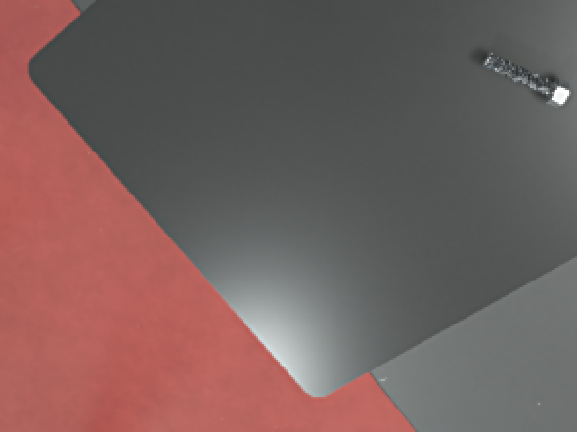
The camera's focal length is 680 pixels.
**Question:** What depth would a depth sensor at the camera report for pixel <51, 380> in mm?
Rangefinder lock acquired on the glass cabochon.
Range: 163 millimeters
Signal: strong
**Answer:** 1657

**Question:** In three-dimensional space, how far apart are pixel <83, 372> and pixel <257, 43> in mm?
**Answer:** 1416

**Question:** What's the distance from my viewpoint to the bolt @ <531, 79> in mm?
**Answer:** 362

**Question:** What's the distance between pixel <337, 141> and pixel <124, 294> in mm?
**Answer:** 1224

